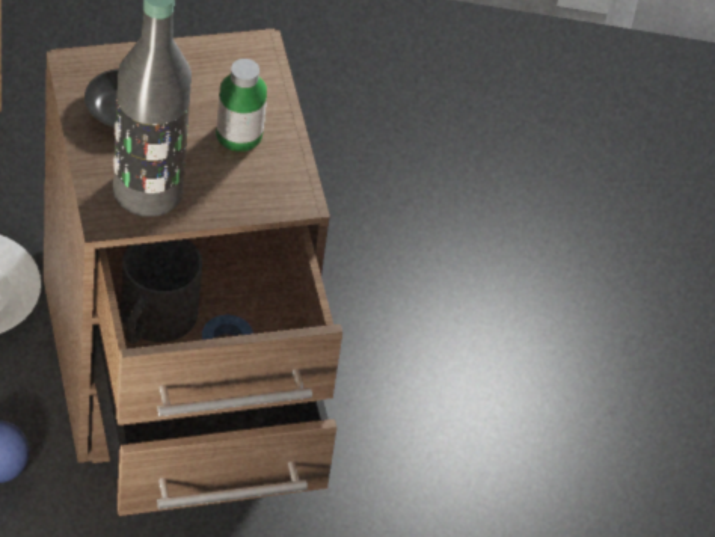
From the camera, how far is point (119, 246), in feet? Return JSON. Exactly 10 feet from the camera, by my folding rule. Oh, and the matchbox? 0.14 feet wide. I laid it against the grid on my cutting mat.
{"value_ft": 10}
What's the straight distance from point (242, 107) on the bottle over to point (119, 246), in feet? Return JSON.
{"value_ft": 0.8}
